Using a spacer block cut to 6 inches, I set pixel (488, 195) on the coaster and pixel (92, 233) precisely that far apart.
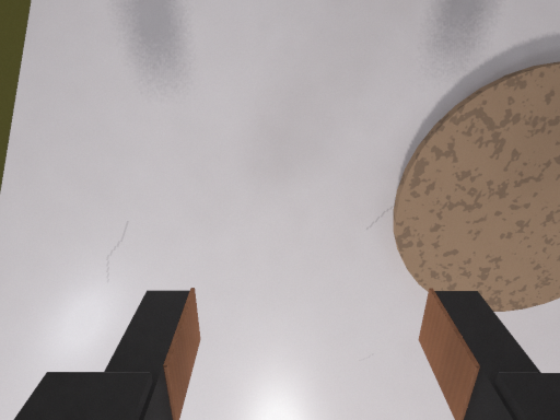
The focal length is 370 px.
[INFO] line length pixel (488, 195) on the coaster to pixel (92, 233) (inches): 6
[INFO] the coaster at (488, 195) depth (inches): 5.5
